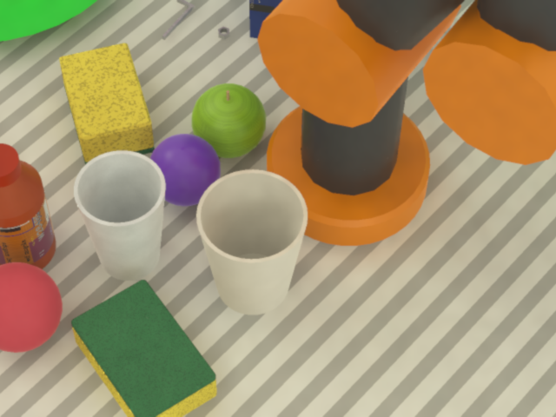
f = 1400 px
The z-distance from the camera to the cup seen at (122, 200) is 42.5 inches.
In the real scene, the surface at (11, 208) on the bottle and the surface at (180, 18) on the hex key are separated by 11.5 inches, point to point.
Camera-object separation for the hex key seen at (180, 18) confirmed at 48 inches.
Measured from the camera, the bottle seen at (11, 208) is 39.7 inches away.
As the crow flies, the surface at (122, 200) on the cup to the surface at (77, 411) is 6.5 inches.
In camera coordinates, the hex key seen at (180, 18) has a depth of 48 inches.
